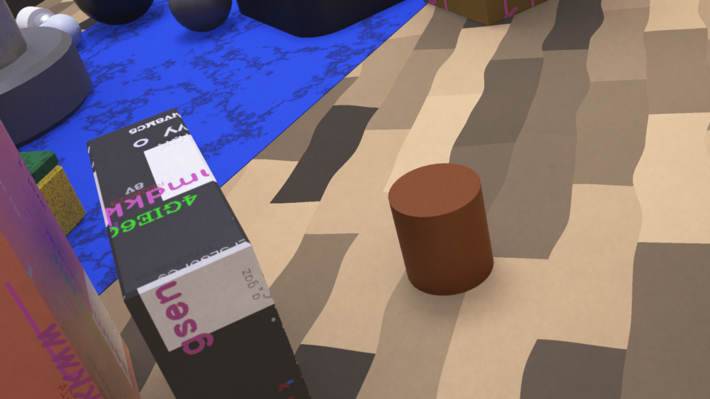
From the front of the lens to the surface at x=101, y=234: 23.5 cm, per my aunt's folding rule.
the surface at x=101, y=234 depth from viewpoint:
23.5 cm.
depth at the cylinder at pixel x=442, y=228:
16.5 cm.
